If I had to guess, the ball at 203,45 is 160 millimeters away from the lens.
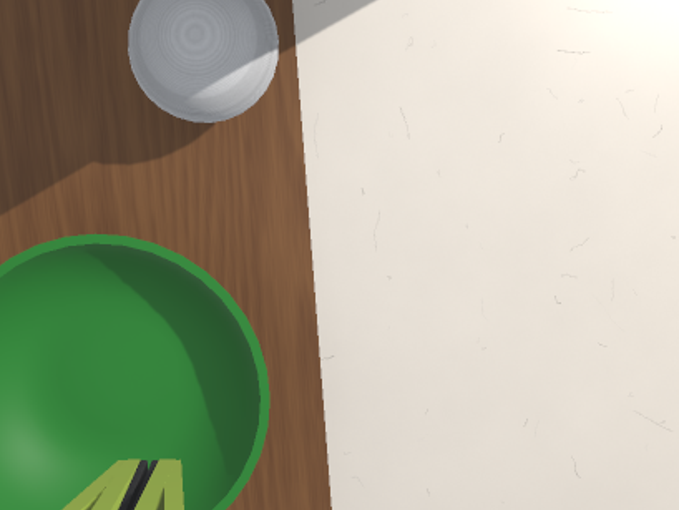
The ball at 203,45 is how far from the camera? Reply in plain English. The depth of the ball at 203,45 is 169 millimeters.
